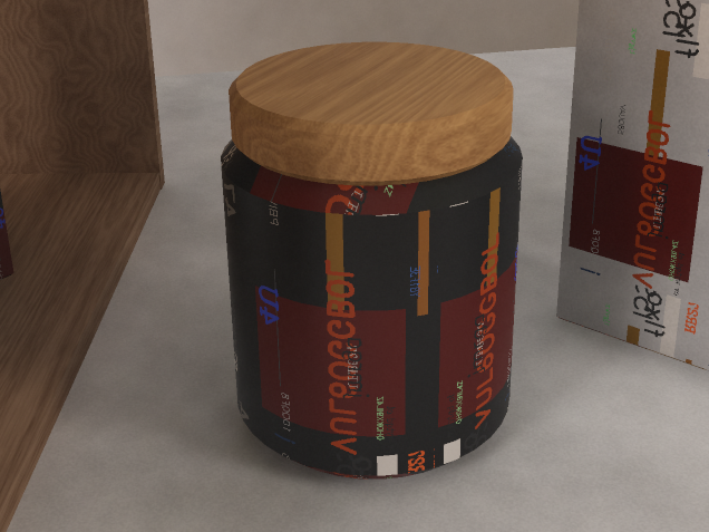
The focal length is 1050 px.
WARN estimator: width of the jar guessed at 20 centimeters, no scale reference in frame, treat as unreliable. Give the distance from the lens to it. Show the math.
Actual span: about 7.3 cm
Endpoints: (227, 260), (516, 260)
Apparent span = 516 - 227 = 289 px
Distance = focal length * actual span / apparent span = 1050 * 7.3 / 289 = 26.5 cm
